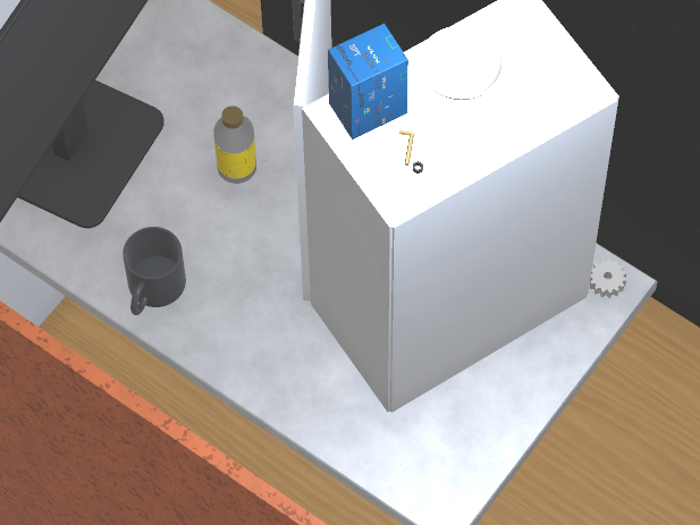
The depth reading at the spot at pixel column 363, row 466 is 3.7 m.
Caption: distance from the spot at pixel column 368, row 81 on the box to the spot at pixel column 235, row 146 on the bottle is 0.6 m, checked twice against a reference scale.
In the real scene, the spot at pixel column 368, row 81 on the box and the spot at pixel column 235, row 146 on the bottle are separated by 0.6 m, point to point.
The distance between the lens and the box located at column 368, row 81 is 3 m.
